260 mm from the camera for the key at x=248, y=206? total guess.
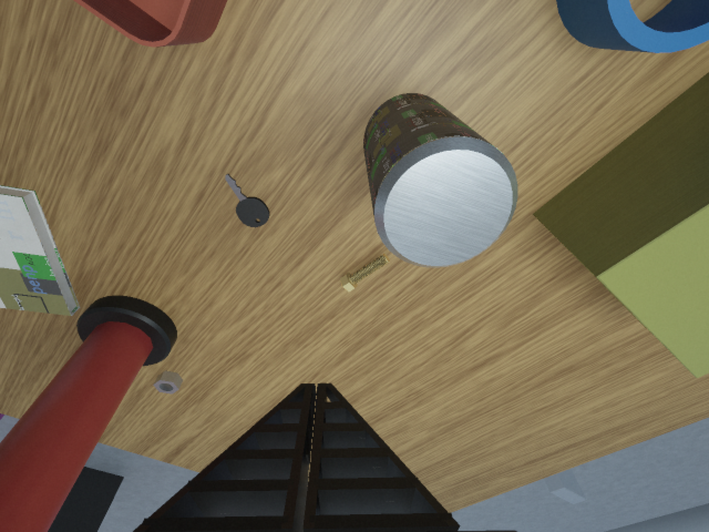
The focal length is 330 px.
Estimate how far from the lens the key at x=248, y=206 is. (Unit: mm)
About 274 mm
